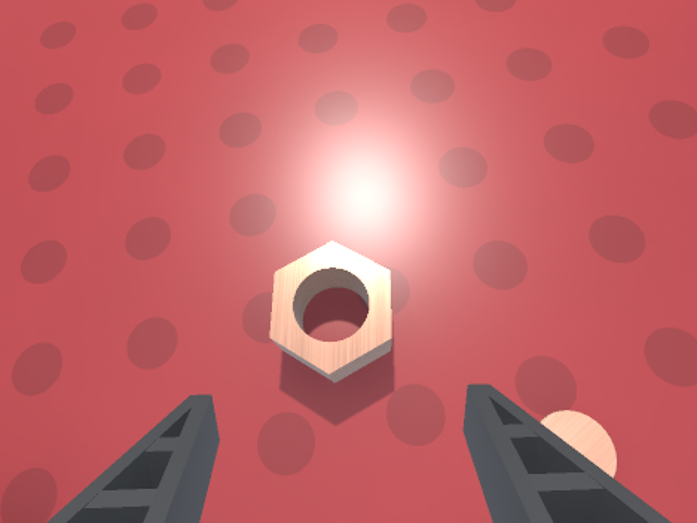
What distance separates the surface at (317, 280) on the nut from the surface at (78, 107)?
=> The distance is about 0.152m.
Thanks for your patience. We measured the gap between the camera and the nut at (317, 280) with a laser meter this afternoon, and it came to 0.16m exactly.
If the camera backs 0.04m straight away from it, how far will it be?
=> It works out to 0.2m.
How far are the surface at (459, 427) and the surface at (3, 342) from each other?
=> It comes to 0.169m.
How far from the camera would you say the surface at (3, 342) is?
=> It's 0.172m away.
